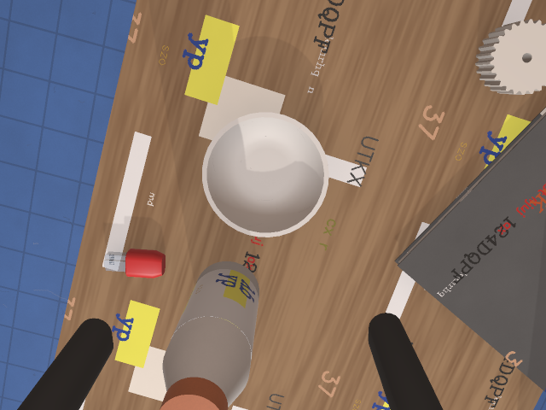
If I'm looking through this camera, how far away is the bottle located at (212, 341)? ~248 millimeters
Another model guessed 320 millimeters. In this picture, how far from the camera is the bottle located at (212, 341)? ~248 millimeters
